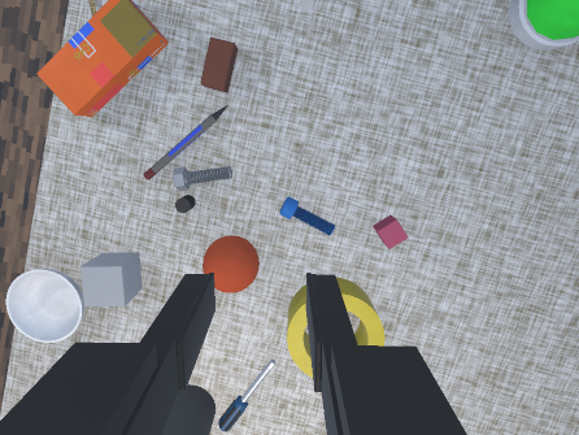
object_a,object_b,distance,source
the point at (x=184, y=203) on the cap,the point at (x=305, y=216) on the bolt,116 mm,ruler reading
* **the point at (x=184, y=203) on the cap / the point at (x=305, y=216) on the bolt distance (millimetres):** 116
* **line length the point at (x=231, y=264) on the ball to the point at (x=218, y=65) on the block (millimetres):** 176
